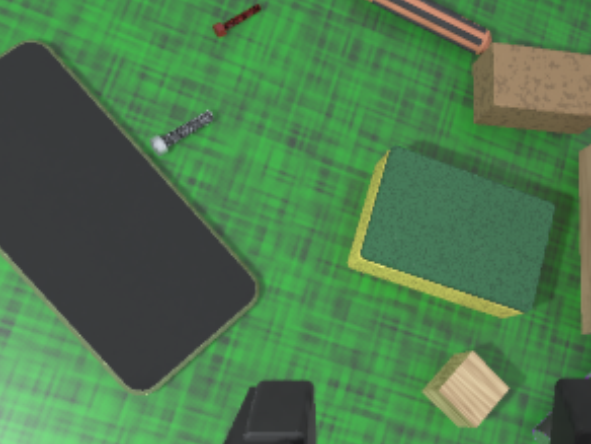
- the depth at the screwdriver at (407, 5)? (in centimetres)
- 42.1 centimeters
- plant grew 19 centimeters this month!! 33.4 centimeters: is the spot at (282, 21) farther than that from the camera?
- yes
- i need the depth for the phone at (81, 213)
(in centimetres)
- 37.7 centimeters
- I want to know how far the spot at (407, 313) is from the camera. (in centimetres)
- 39.9 centimeters
